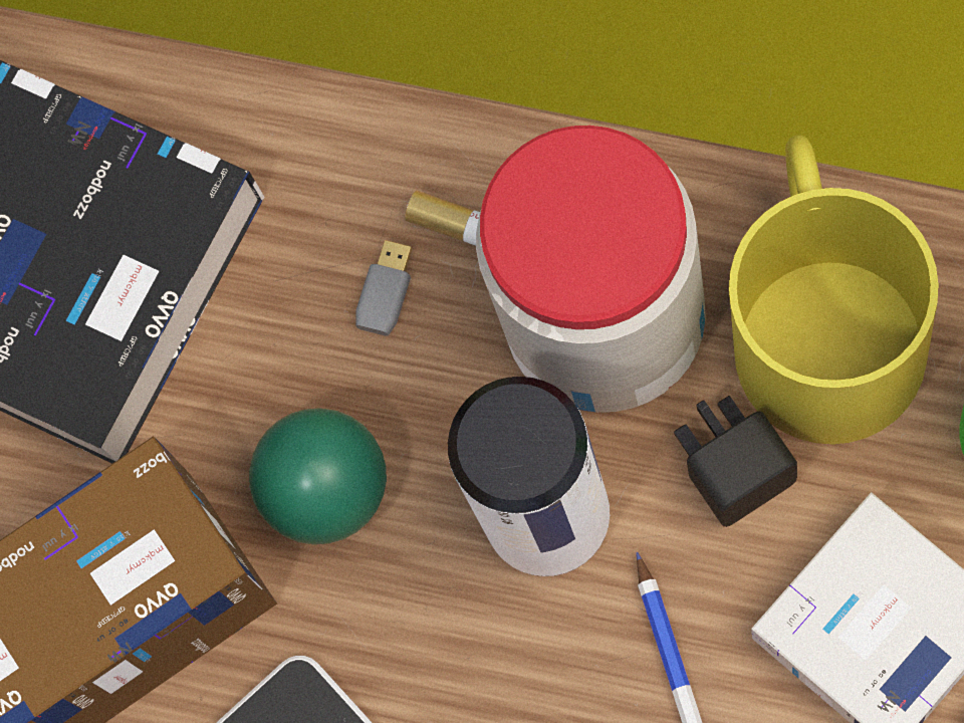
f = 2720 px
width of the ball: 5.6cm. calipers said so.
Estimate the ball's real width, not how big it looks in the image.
5.6cm

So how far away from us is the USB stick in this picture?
about 117.9cm

